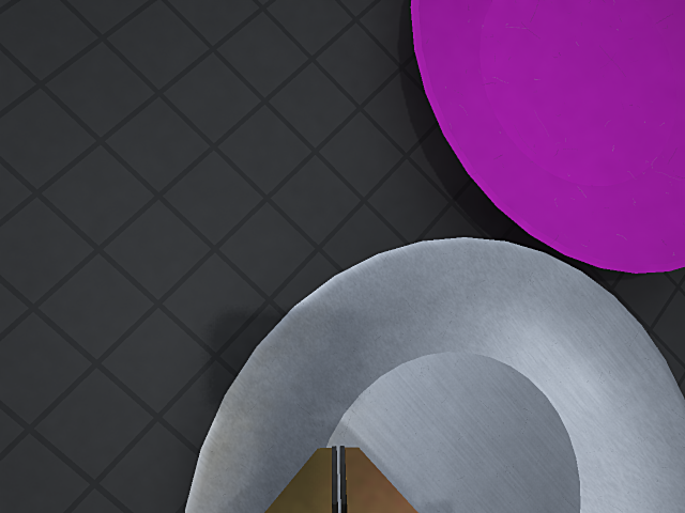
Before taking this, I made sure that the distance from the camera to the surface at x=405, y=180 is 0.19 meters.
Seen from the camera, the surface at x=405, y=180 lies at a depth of 0.19 meters.
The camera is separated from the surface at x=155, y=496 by 0.15 meters.
